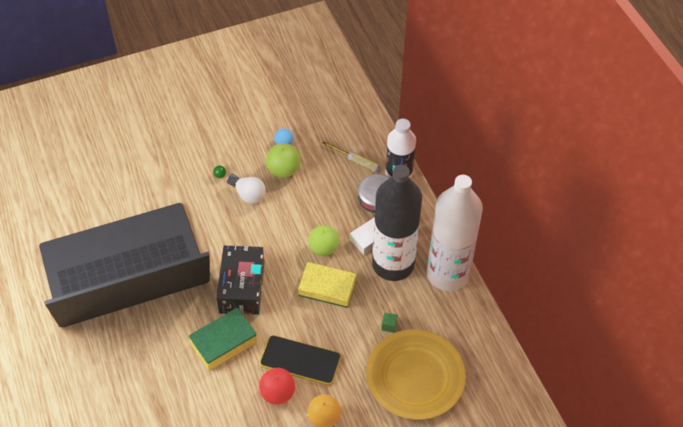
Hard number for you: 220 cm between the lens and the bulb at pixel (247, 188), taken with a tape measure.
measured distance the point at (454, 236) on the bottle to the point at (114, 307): 68 cm.
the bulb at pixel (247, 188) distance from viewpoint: 220 cm.
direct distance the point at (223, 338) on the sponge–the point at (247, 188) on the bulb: 35 cm.
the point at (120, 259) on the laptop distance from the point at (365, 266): 50 cm.
